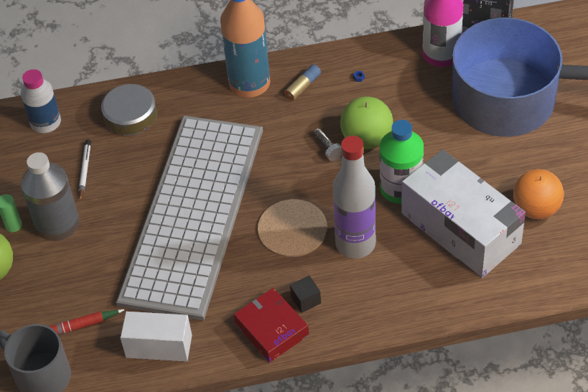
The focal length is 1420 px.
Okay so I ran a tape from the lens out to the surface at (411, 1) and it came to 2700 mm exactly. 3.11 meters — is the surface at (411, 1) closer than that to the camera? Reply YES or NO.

YES.

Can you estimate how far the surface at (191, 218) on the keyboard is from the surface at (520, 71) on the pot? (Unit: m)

0.46

